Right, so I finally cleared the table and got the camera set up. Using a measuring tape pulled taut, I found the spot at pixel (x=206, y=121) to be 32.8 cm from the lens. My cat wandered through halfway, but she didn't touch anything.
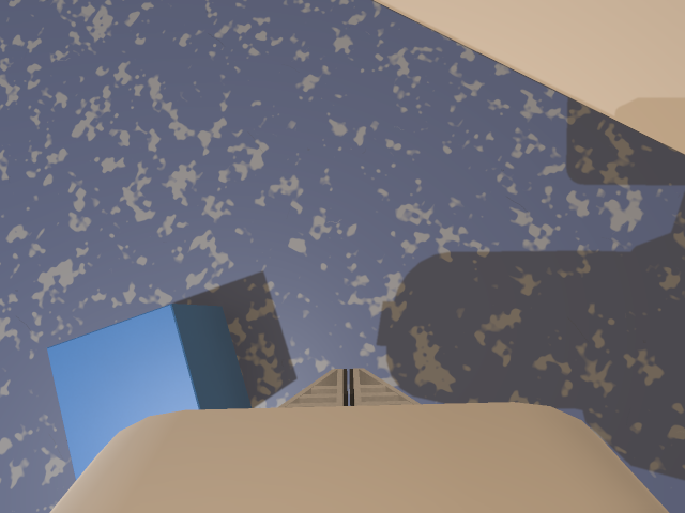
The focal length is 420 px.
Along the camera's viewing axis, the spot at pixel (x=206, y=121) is 32.8 cm out.
